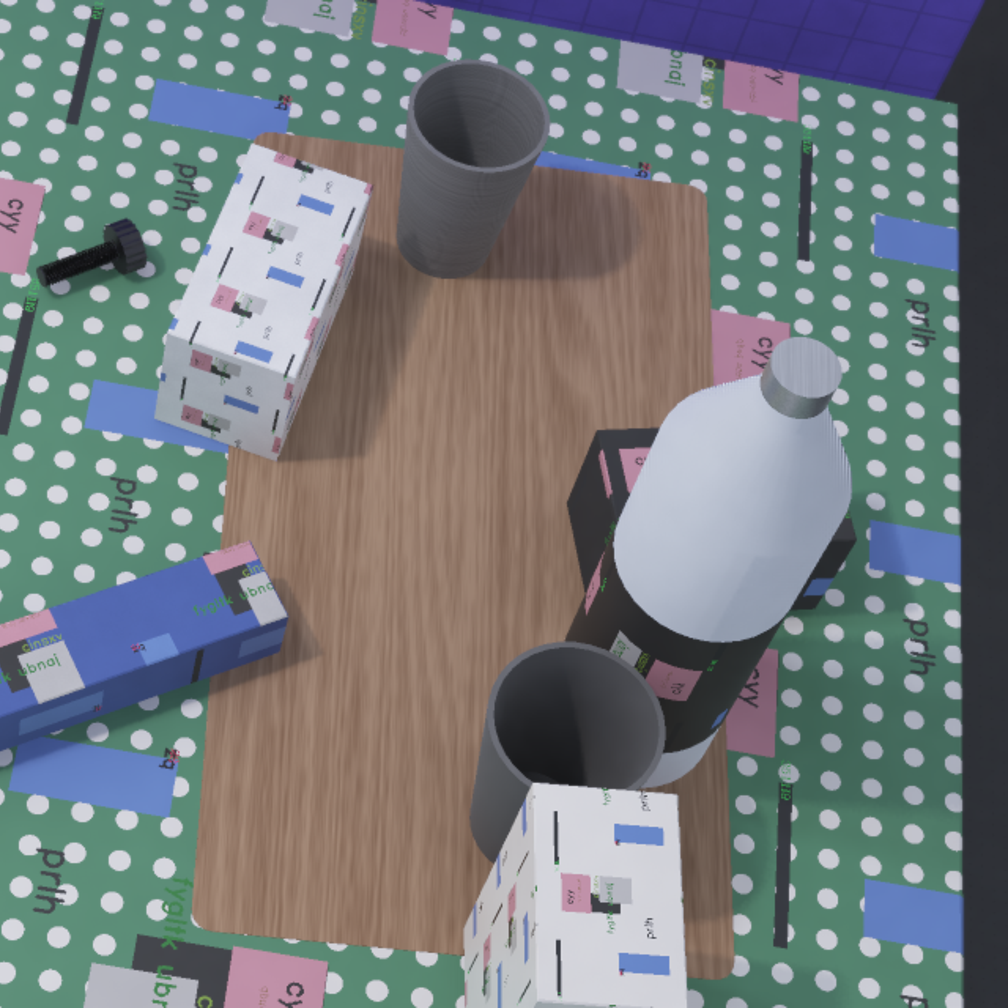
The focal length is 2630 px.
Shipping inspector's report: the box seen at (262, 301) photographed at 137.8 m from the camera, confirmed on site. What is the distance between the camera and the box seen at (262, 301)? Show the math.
137.8 m can't be right, so I'll go by the picture.
Actual span ≈ 15.4 cm
Endpoints: (206, 435), (315, 165)
Span in the image = √((315 − 206)² + (435 − 165)²) = 291 px
Depth = focal length × actual span ÷ span in the image = 2630 × 15.4 ÷ 291 = 139.2 cm
